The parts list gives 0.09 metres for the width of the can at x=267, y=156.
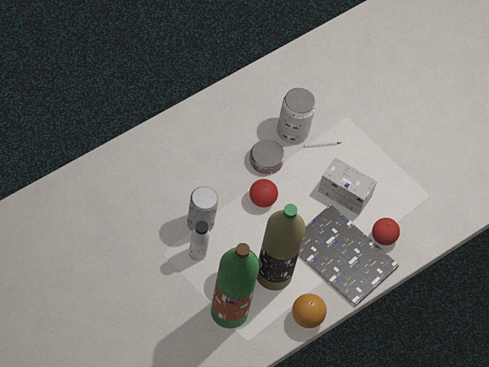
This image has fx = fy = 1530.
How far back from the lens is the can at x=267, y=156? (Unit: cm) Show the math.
True size = 9.0 cm (your figure)
Edge pixels: (250, 152), (282, 160)
Apparent size = sqrt((282 - 250)**2 + (160 - 152)**2) = 33 px
Depth = focal length * true size / apparent size = 1530 * 9.0 / 33 = 417.3 cm
